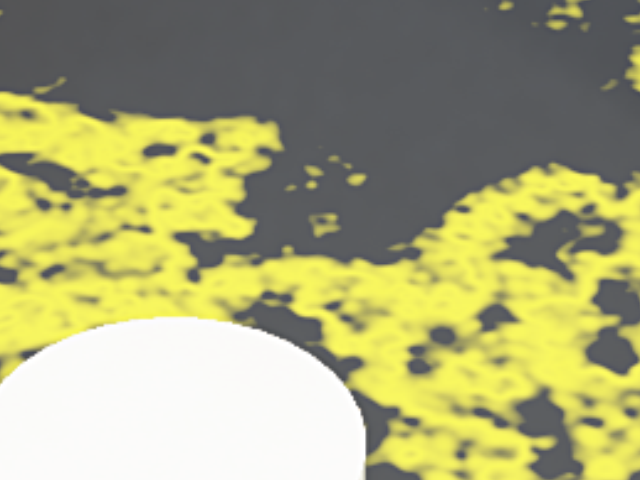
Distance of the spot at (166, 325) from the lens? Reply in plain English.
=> Along the camera's viewing axis, the spot at (166, 325) is 0.282 metres out.
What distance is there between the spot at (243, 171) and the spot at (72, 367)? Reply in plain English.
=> The spot at (243, 171) and the spot at (72, 367) are 0.078 metres apart.
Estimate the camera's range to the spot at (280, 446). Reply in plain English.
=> Seen from the camera, the spot at (280, 446) lies at a depth of 0.267 metres.
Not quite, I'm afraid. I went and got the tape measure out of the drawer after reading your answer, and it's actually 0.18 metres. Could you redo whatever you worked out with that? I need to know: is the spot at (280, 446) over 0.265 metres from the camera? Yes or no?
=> no
